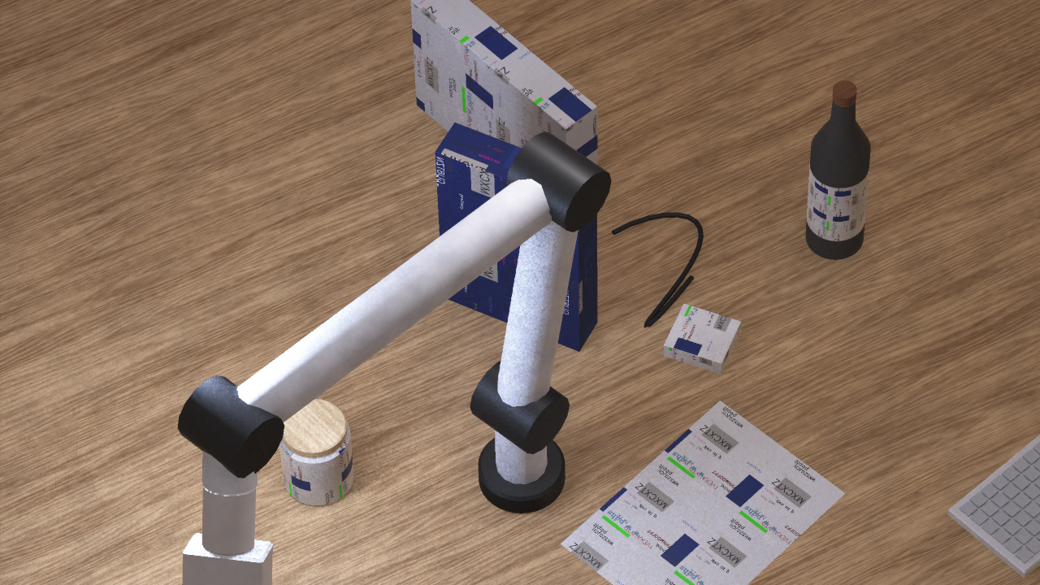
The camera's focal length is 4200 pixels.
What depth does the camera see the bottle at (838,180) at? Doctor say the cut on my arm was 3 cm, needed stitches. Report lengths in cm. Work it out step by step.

True size ≈ 7.4 cm
Edge pixels: (809, 167), (867, 172)
Size in pixels = √((867 - 809)² + (172 - 167)²) = 58 px
Depth = focal length · true size / size in pixels = 4200 · 7.4 / 58 = 535.9 cm
